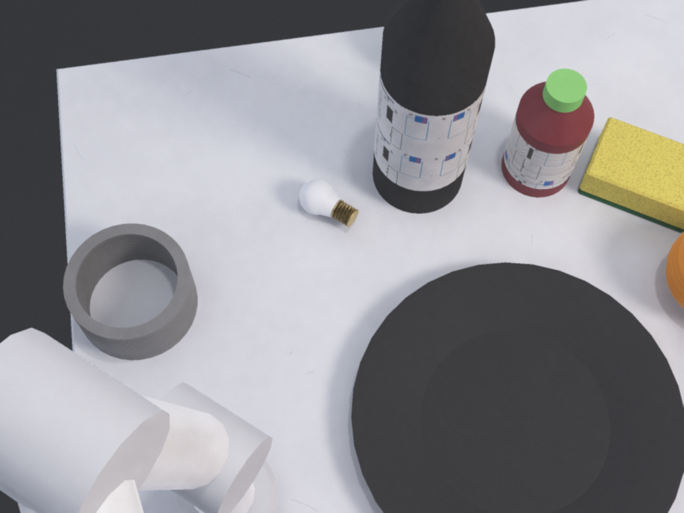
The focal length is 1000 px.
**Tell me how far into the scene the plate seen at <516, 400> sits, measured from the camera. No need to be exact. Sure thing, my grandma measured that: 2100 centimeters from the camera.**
2100 centimeters can't be right. It looks like about 76 centimeters.

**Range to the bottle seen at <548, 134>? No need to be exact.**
75 centimeters

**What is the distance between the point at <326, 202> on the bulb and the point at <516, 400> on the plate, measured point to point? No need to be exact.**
21 centimeters

